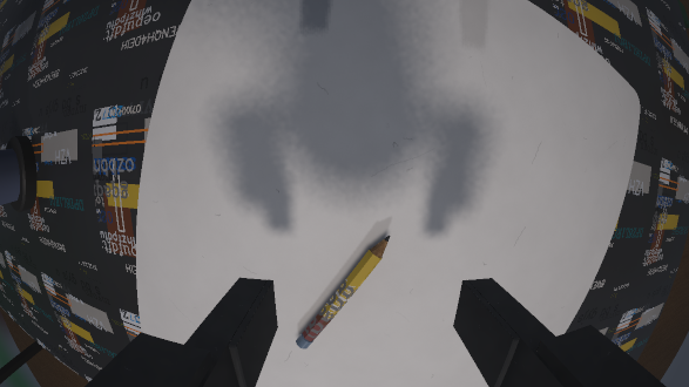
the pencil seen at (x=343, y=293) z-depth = 6.3 inches
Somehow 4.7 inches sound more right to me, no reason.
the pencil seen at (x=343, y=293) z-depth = 6.3 inches
